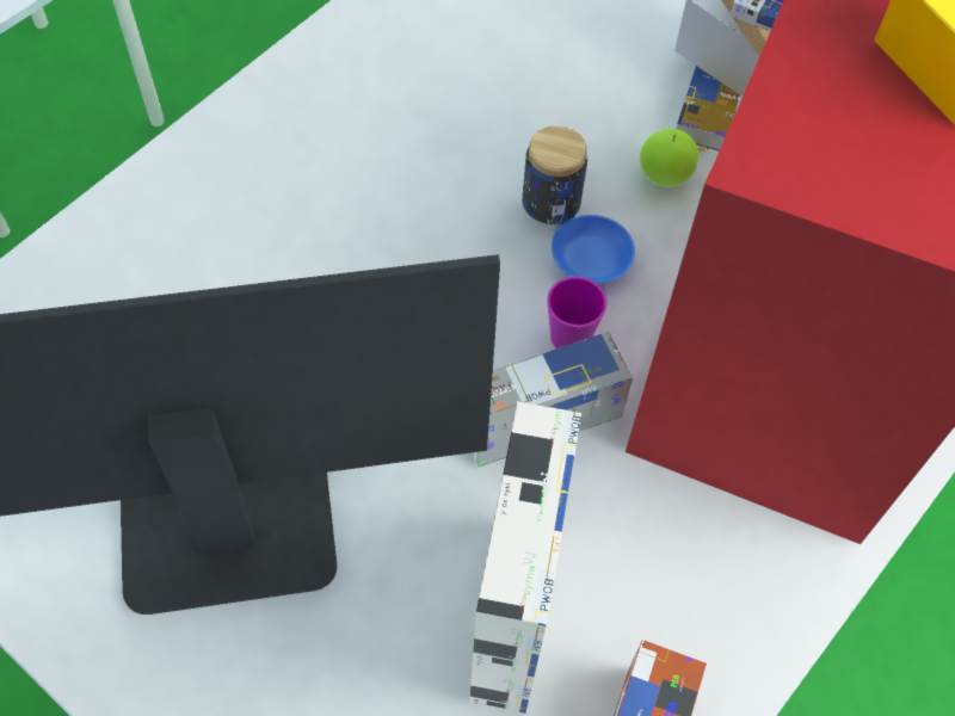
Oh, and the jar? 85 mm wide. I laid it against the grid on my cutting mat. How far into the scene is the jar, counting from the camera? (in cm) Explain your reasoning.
True size = 8.5 cm (as stated)
Edges: (524, 172), (583, 177)
Size in the image = sqrt((583 - 524)**2 + (177 - 172)**2) = 59 px
Focal length ~ 1250 px
Distance from the camera = focal length * true size / size in the image = 1250 * 8.5 / 59 = 180.1 cm
